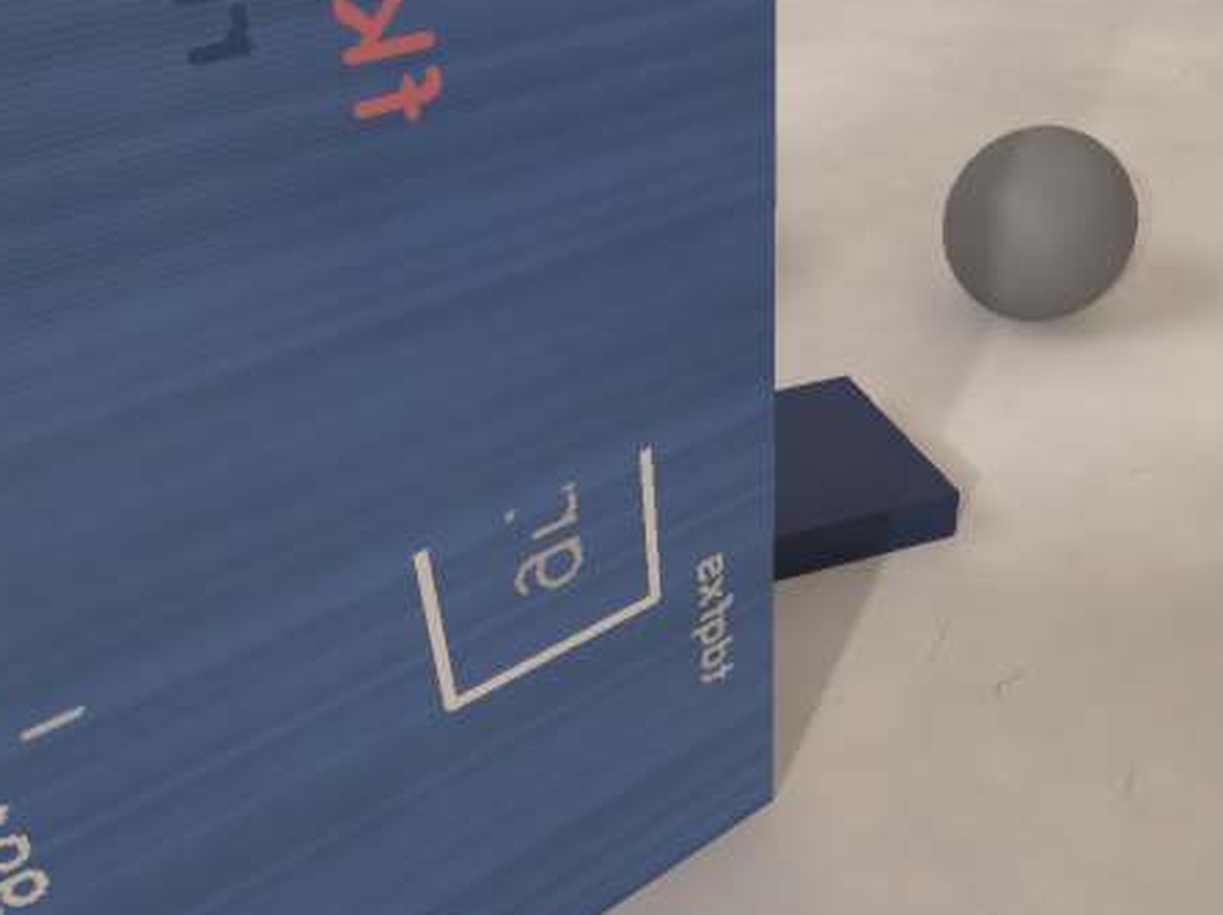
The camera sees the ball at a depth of 10.6 in.
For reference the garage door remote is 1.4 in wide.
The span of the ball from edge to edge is 1.6 in.
